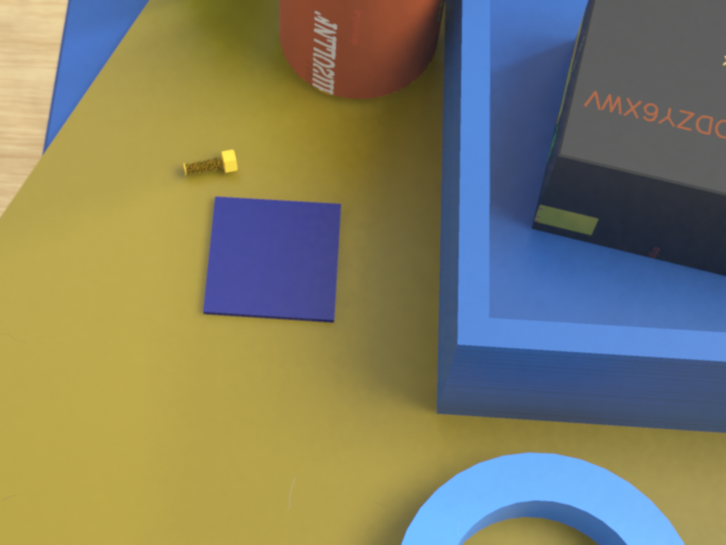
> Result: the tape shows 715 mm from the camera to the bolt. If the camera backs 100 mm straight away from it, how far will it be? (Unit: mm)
815 mm
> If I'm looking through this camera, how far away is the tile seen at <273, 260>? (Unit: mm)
694 mm
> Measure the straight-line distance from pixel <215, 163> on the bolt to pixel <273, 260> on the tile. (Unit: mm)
63 mm
